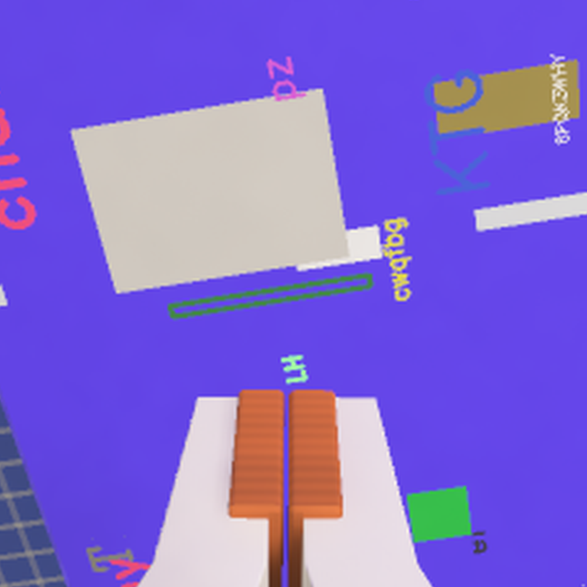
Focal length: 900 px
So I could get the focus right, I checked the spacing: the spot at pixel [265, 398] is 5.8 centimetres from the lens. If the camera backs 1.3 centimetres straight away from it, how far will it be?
7.1 centimetres.
